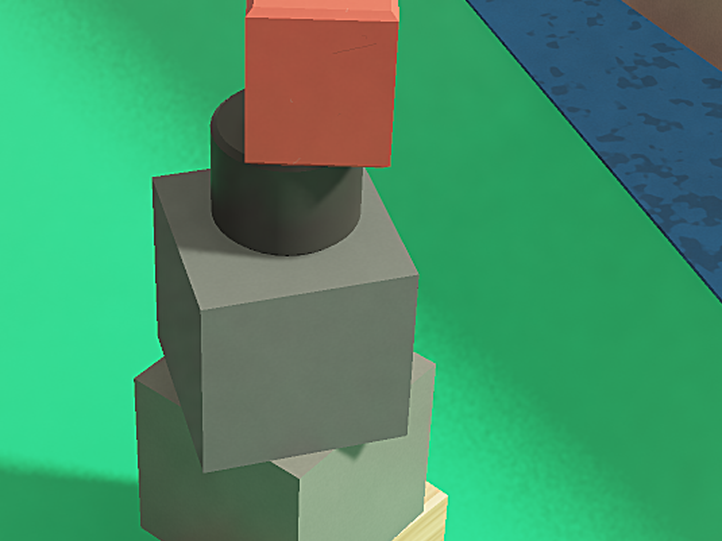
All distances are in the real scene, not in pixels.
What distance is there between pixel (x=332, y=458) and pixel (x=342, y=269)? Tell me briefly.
About 46mm.
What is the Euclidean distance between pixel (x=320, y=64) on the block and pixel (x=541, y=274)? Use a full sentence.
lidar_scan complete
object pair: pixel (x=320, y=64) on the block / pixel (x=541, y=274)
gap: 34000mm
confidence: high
I think there's been a mix-up: it looks like 225mm, not 34000mm.
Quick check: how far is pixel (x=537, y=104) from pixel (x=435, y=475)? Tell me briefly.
172mm or so.
